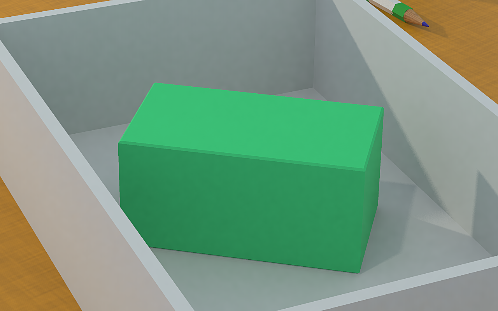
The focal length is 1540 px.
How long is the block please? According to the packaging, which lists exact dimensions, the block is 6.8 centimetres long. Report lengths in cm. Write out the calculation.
Real size = 6.8 cm (from the question)
No estimate is needed, so the answer is 6.8 cm.
